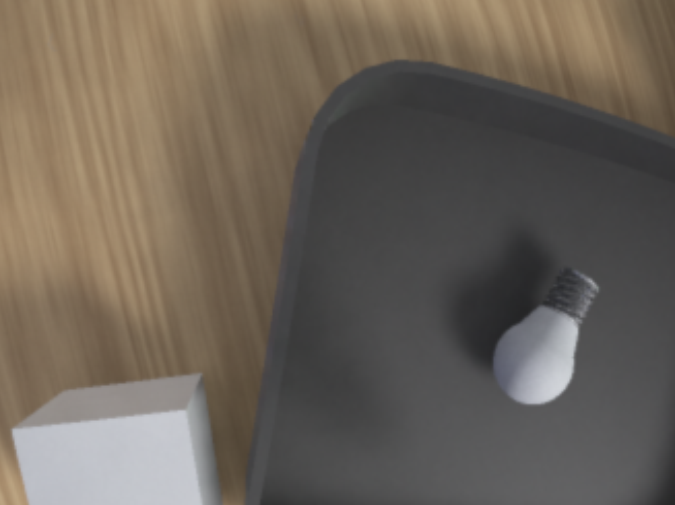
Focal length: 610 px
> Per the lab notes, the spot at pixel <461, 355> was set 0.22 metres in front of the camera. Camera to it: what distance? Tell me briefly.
0.22 metres.
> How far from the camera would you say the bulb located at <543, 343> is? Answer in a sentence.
That's 0.2 metres.
